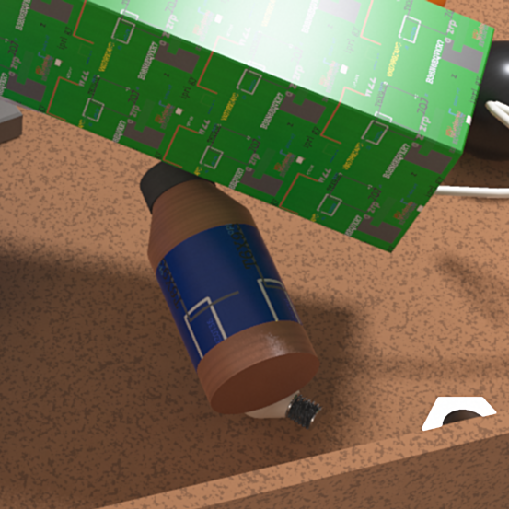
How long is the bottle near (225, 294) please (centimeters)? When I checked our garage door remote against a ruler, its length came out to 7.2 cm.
11 cm

